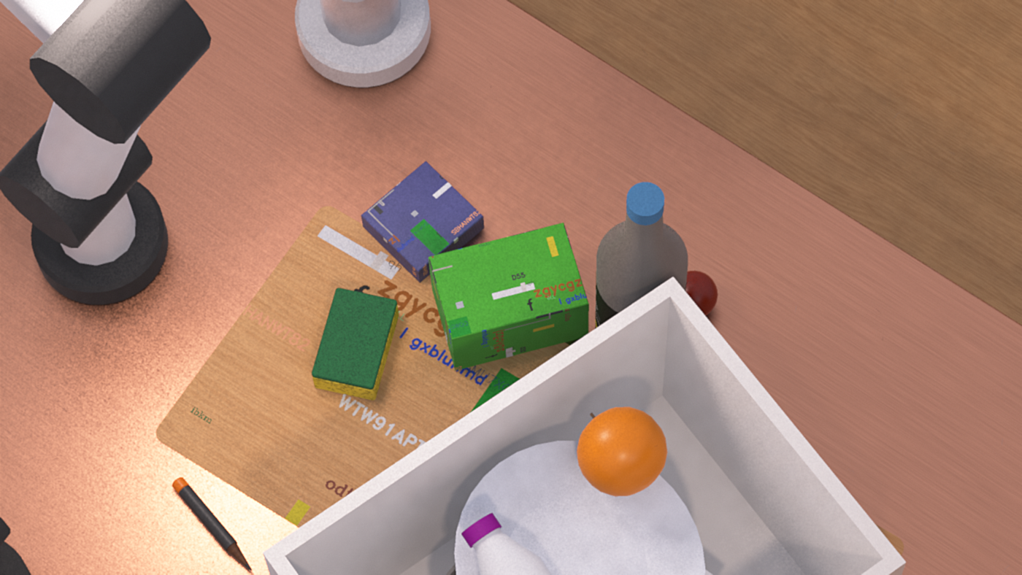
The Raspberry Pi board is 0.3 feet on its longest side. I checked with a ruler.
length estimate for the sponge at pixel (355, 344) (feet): 0.3
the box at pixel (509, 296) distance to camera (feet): 7.9
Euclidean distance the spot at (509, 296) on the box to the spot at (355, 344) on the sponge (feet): 0.5
